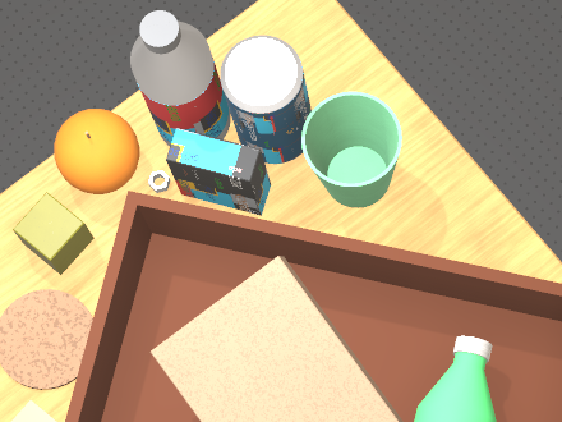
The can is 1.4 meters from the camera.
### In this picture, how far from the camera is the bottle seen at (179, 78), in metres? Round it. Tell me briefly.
In camera coordinates, the bottle seen at (179, 78) has a depth of 1.4 meters.

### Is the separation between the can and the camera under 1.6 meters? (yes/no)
yes

